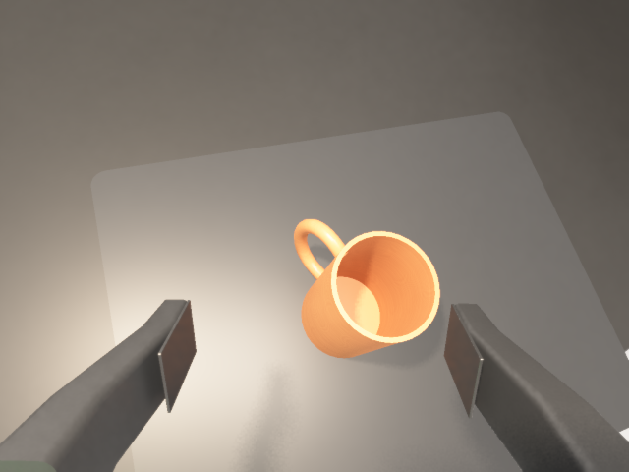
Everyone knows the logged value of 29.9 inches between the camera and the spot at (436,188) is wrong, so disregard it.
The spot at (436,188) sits 16.5 inches from the camera.
